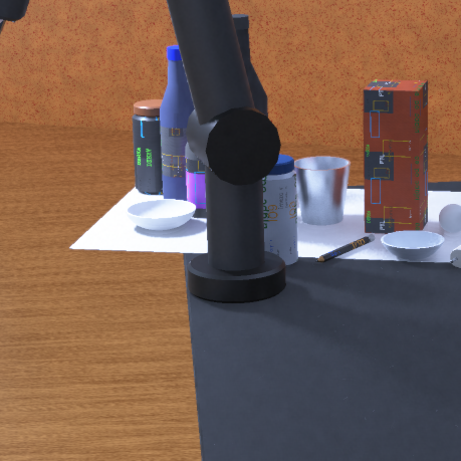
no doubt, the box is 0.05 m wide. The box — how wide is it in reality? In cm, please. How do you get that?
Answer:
Actual span = 5.0 cm (from the question)
No estimate is needed, so the answer is 5.0 cm.
